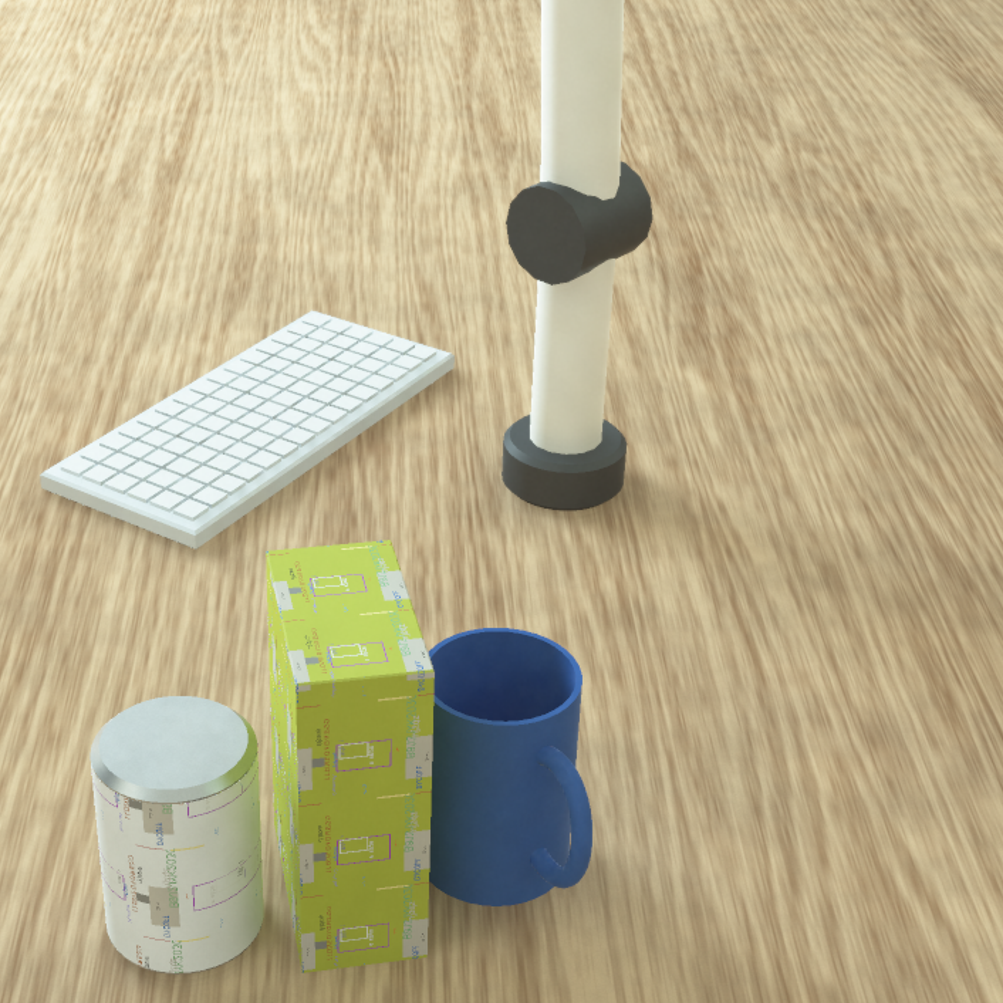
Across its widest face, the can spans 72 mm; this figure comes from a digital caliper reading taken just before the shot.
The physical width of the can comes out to 72 mm.
